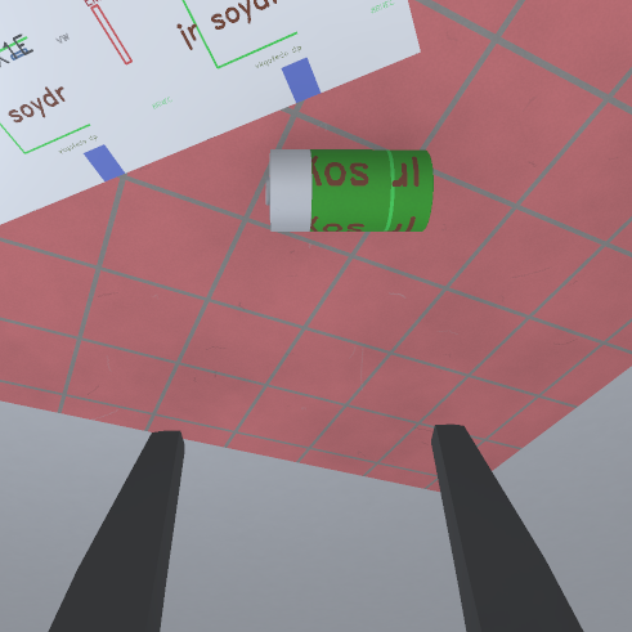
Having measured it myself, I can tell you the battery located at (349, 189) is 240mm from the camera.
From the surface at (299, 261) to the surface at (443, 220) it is 77mm.
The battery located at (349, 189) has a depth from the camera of 240mm.
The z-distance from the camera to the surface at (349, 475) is 2903mm.
